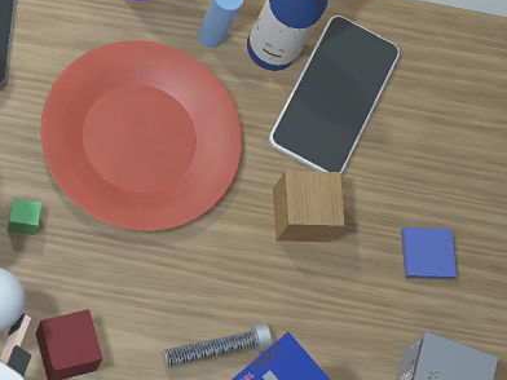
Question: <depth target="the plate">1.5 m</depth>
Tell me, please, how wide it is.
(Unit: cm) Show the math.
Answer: Distance from the camera ~ 150.0 cm, as given
Edge pixels: (55, 178), (226, 92)
Size in the image = sqrt((226 - 55)**2 + (178 - 92)**2) = 191 px
Focal length ~ 1570 px
Real size = distance from the camera * size in the image / focal length = 150.0 * 191 / 1570 = 18.2 cm
